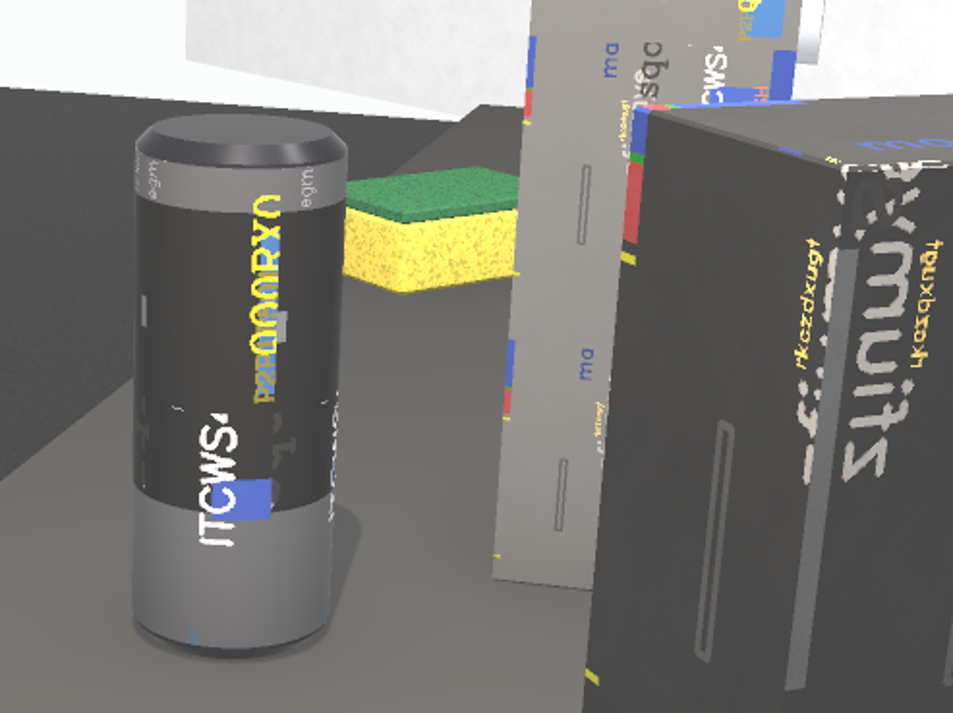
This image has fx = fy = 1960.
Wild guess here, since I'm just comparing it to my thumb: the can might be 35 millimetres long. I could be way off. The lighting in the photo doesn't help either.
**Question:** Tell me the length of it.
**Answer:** approx. 138 millimetres

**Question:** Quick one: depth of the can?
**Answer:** approx. 478 millimetres

